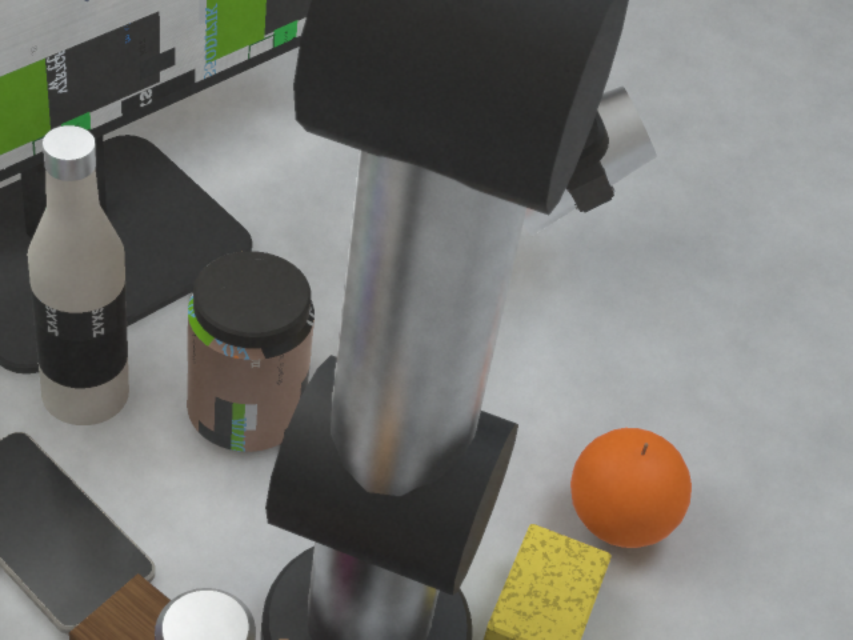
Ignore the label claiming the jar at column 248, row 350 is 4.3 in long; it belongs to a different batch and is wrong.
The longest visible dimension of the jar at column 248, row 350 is 5.5 in.
